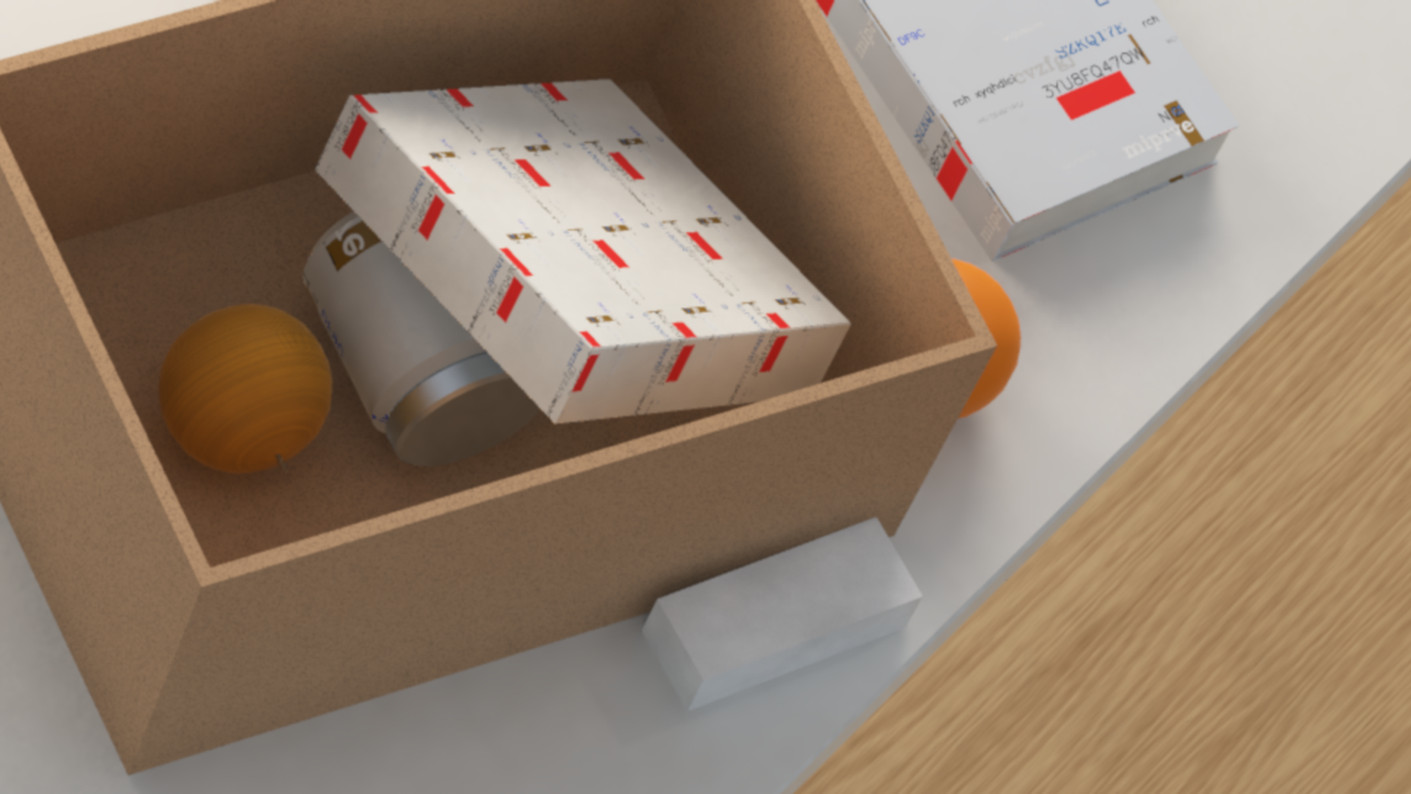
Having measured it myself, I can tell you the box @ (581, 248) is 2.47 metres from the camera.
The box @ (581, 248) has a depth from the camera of 2.47 metres.
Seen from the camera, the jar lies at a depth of 2.5 metres.
